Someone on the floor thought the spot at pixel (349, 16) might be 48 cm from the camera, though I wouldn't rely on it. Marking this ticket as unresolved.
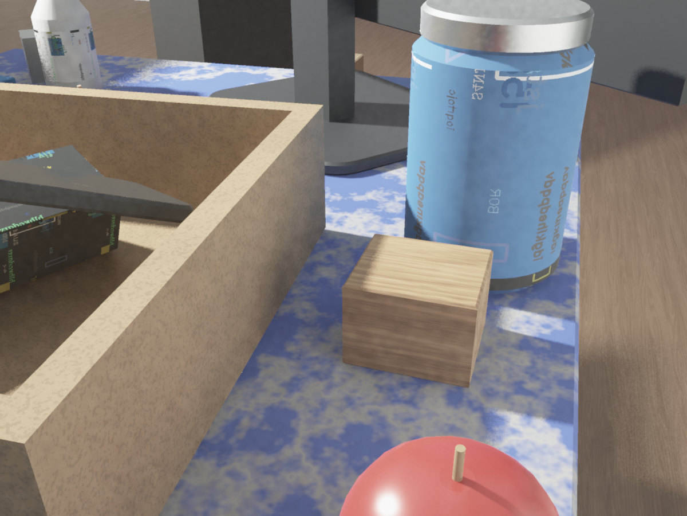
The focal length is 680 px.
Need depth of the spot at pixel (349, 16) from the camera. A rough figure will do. Around 52 cm
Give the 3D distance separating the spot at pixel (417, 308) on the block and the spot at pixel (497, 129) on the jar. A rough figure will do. Around 9 cm
